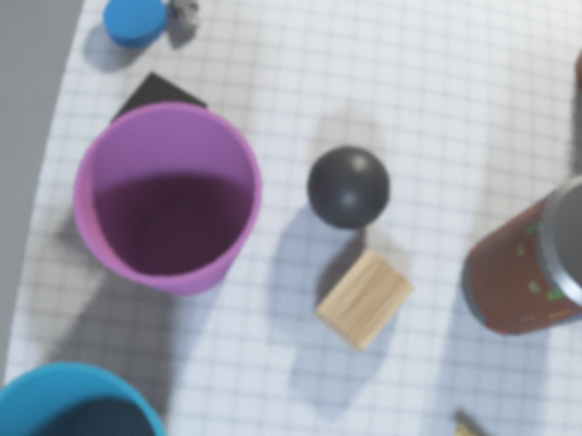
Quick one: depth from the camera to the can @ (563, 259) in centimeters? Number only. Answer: 26.9
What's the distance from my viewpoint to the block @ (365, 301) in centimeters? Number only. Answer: 35.6
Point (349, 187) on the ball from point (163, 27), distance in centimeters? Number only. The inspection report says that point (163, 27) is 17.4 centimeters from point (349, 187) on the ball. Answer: 17.4
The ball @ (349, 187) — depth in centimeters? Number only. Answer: 34.9
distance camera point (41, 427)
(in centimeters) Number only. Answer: 29.7
